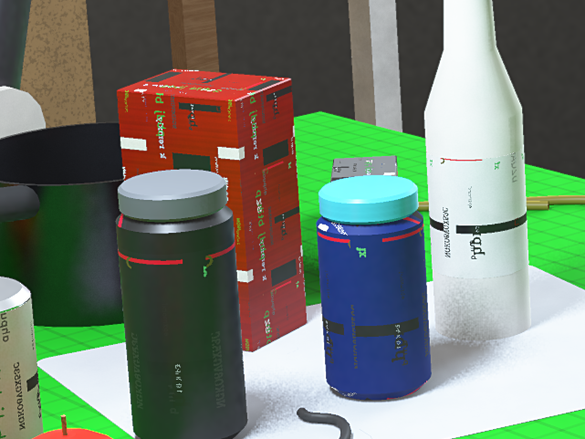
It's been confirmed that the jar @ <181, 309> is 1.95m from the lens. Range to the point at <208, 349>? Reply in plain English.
Measured from the camera, the point at <208, 349> is 1.96m away.

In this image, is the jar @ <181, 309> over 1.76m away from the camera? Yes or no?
yes

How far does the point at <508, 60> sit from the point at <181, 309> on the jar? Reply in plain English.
From the point at <181, 309> on the jar to the point at <508, 60> it is 5.41m.

